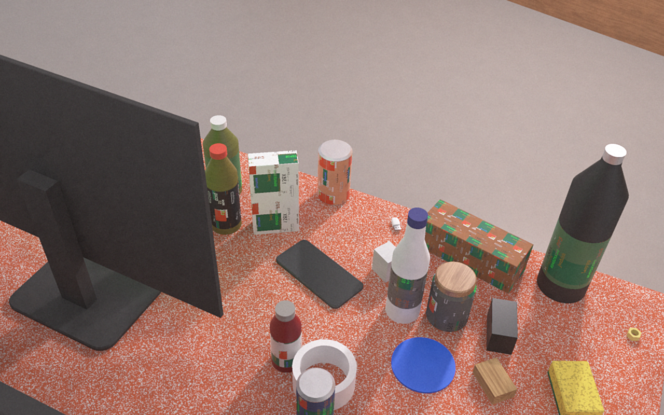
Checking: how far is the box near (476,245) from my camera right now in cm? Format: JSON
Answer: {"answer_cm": 119.2}
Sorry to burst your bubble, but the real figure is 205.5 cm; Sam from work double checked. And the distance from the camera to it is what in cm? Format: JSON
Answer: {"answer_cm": 205.5}
